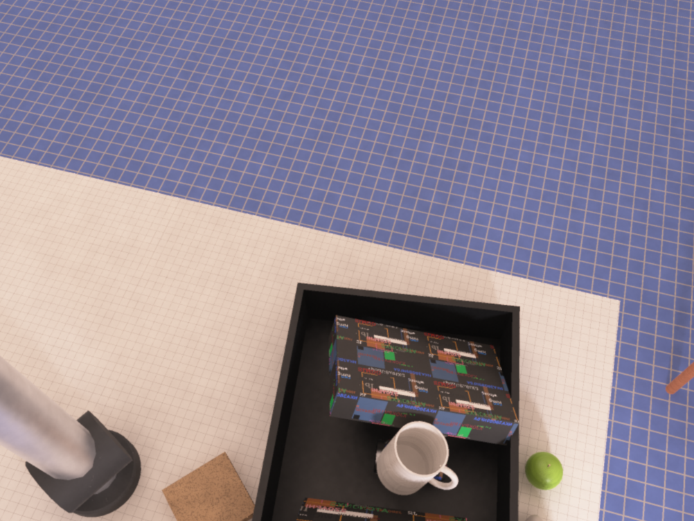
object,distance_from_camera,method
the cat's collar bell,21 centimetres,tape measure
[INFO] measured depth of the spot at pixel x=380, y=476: 106.8 centimetres.
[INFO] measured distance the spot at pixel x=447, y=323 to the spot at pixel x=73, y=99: 182.8 centimetres.
